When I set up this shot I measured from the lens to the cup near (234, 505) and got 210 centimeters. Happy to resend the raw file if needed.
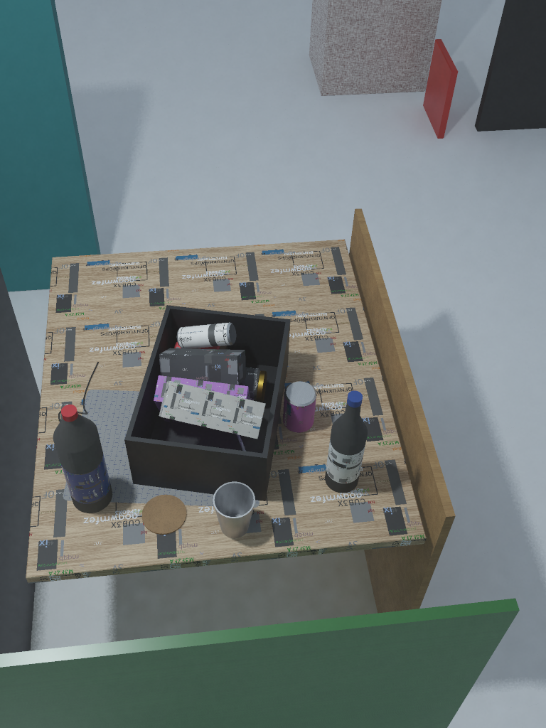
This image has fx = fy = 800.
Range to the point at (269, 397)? Depth: 238 centimeters.
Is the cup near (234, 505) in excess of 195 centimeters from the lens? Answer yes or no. yes
